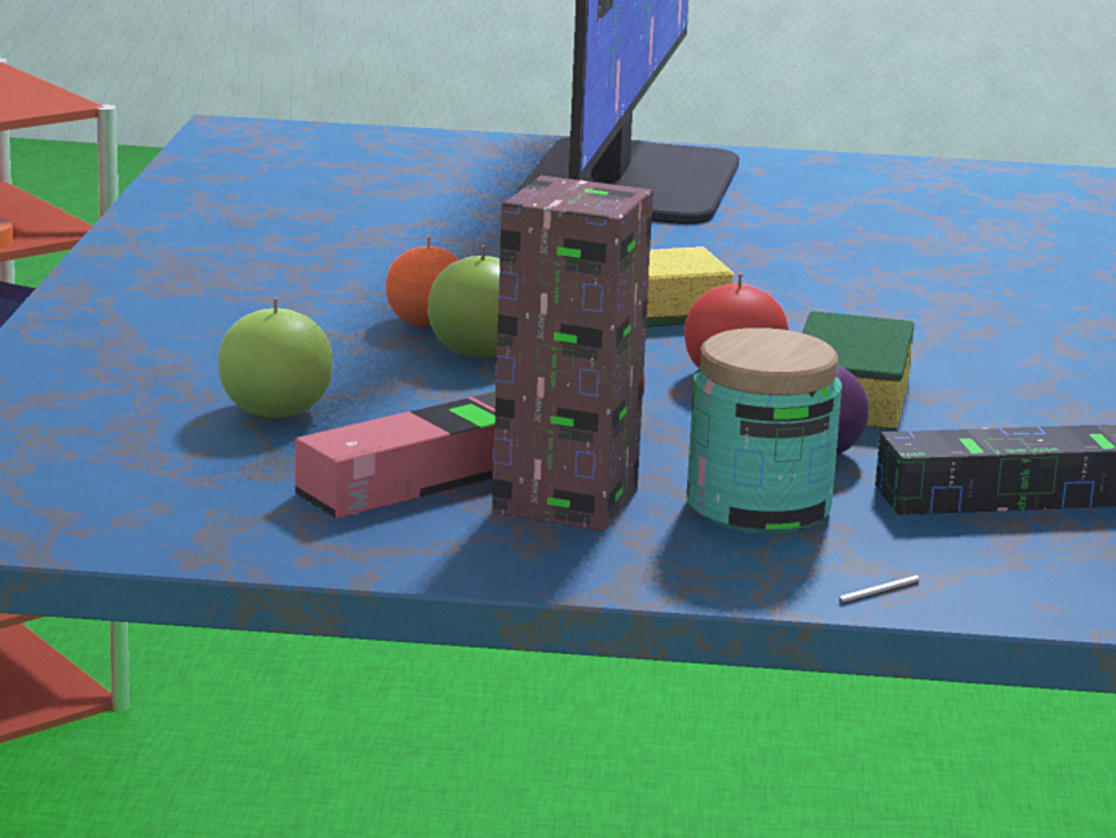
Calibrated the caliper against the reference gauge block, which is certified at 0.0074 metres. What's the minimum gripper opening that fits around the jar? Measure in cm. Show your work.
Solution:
Distance: about 148.0 cm
Opposite edges: (692, 425), (837, 437)
Size in the image = sqrt((837 - 692)^2 + (437 - 425)^2) = 145 px
Focal length: about 2510 px
Physical size = distance * size in the image / focal length = 148.0 * 145 / 2510 = 8.5 cm
